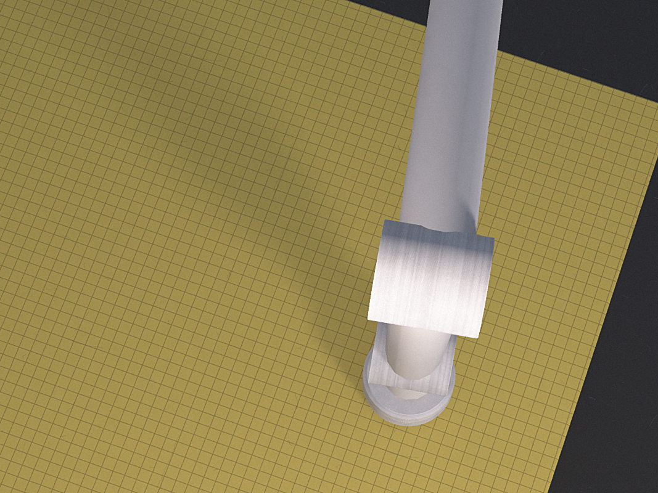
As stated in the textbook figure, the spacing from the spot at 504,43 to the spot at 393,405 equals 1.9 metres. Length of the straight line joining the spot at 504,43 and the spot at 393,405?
1.9 metres

